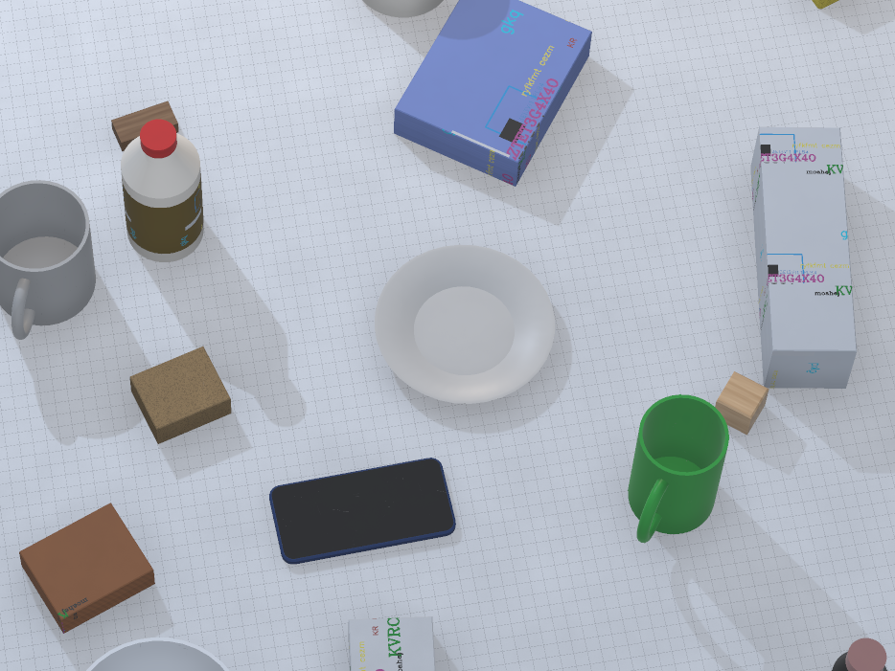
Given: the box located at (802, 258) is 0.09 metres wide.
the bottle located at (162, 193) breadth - 0.07 metres
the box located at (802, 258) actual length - 0.26 metres
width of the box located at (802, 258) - 0.09 metres
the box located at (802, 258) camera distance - 3.29 metres
